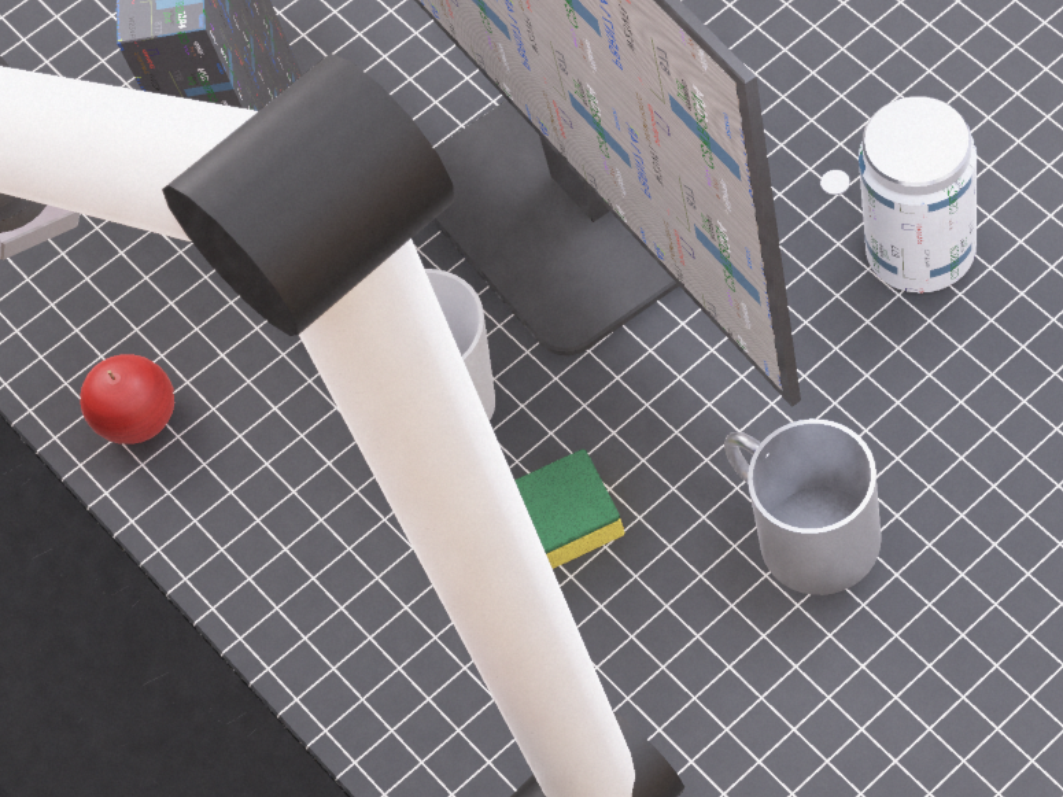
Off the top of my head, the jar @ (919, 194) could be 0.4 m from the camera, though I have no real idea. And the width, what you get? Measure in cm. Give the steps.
Distance from the camera ≈ 160.7 cm
Endpoints: (862, 194), (975, 194)
Apparent size = 975 - 862 = 113 px
Focal length ≈ 2310 px
Real size = distance from the camera × apparent size / focal length = 160.7 × 113 / 2310 = 7.9 cm
